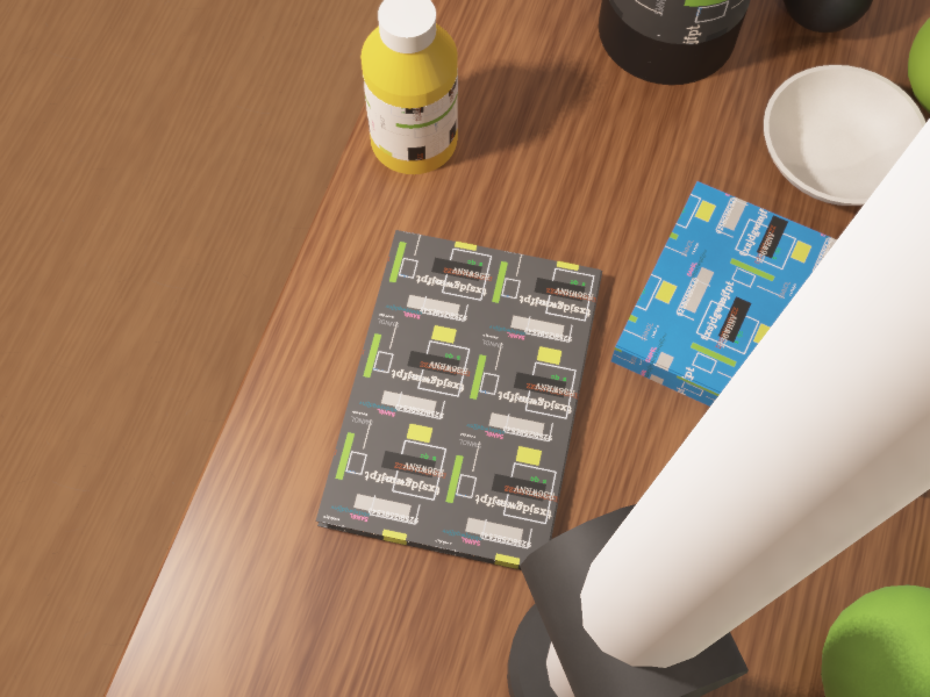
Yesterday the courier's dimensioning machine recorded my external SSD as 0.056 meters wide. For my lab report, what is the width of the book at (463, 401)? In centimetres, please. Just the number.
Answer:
12
